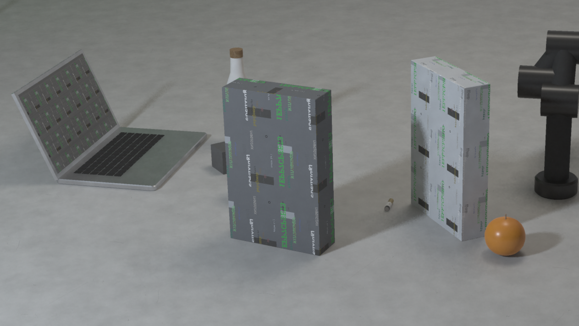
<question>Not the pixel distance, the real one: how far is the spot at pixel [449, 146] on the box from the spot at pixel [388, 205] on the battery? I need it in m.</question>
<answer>Straight-line distance, the spot at pixel [449, 146] on the box to the spot at pixel [388, 205] on the battery: 0.23 meters.</answer>
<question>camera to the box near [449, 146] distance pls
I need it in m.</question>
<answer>The camera is separated from the box near [449, 146] by 2.22 meters.</answer>
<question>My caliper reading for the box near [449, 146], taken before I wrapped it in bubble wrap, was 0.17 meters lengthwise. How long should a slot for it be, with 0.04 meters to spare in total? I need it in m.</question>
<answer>That comes to 0.21 meters.</answer>
